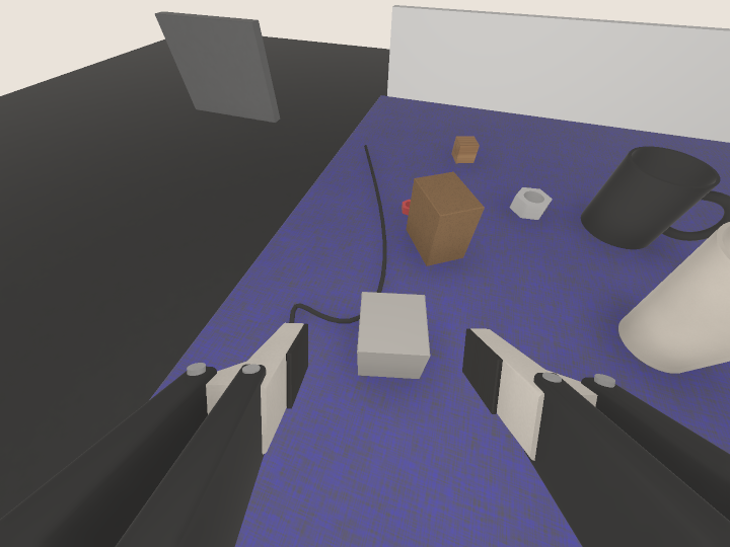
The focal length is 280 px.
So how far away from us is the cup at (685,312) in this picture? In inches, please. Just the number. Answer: 8
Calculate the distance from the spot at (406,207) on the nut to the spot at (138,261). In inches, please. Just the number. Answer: 67.1
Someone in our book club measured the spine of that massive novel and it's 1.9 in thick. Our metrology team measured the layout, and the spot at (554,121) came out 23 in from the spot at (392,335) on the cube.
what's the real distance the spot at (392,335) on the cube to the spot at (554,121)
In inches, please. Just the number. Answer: 23
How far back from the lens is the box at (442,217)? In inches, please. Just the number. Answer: 10.2
